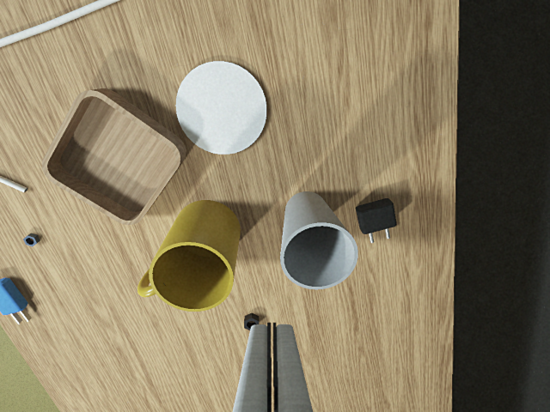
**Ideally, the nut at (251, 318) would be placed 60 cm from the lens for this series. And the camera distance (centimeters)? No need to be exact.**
~42 cm

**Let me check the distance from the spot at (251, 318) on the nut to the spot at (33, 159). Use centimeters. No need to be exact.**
~30 cm

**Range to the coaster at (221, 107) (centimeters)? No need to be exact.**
~33 cm

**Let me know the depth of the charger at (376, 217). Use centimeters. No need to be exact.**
~36 cm

